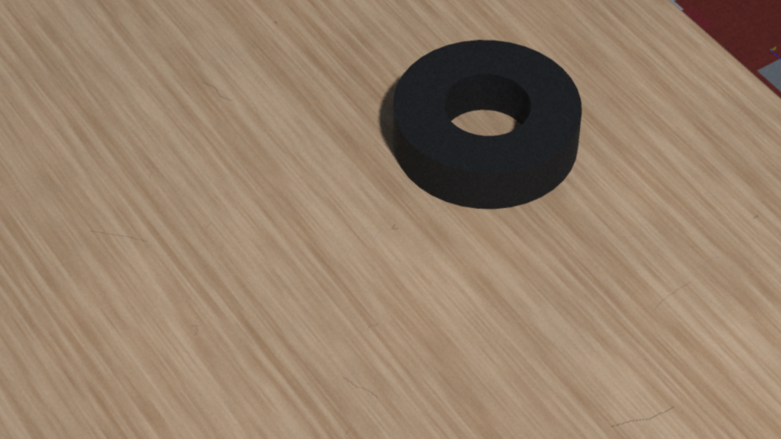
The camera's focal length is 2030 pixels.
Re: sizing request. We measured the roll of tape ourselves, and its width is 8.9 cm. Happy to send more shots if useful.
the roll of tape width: 8.9 cm
